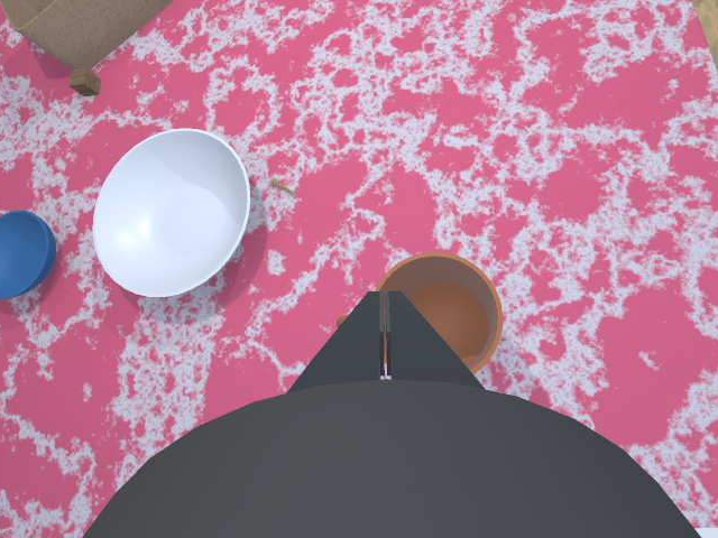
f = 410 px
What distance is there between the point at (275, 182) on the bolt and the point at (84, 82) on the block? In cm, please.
~28 centimeters

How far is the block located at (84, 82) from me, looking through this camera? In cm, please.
~50.8 centimeters

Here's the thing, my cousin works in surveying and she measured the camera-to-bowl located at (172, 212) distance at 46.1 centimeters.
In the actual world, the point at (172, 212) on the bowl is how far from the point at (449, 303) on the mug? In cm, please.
~31.5 centimeters

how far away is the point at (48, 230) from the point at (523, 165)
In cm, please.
~50.7 centimeters

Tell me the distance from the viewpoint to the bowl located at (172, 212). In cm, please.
46.1 centimeters

